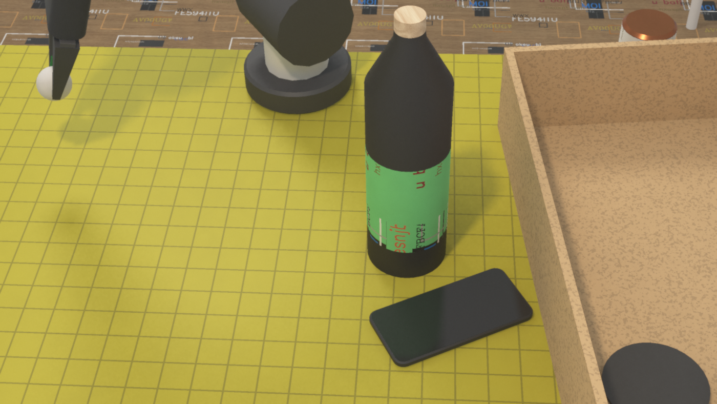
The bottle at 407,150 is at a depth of 1.069 meters.
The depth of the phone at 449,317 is 1.141 meters.
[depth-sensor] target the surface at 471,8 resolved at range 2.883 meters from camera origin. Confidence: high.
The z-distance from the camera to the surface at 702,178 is 1.207 meters.
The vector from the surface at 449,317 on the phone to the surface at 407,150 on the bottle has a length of 0.177 meters.
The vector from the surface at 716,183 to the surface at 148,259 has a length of 0.62 meters.
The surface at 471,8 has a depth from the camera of 2.883 meters.
